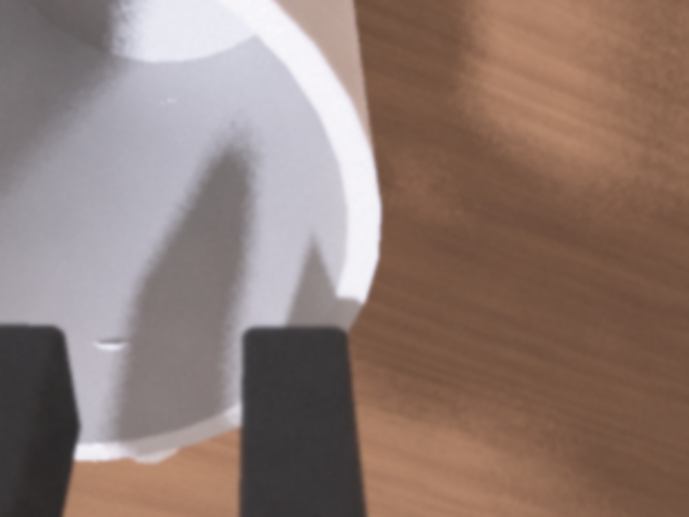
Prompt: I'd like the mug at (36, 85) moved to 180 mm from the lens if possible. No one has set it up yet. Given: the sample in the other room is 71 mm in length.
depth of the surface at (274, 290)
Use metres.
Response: Looks like 0.114 metres.

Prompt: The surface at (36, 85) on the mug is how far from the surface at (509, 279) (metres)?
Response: roughly 0.131 metres

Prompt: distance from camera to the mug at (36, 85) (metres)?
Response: Approximately 0.16 metres.

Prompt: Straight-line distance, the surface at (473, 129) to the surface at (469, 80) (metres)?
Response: My estimate is 0.013 metres.

